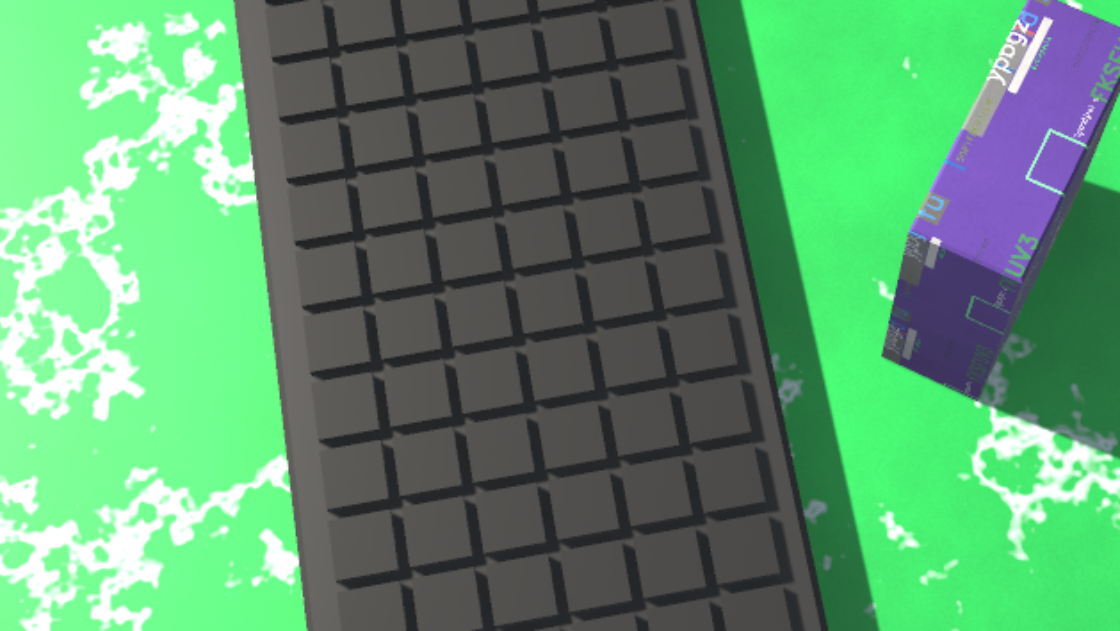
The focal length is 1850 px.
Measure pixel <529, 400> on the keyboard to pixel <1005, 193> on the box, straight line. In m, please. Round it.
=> 0.14 metres
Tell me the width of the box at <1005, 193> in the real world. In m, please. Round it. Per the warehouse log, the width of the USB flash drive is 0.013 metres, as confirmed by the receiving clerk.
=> 0.03 metres
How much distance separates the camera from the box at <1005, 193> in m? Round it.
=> 0.43 metres
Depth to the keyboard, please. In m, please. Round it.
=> 0.49 metres
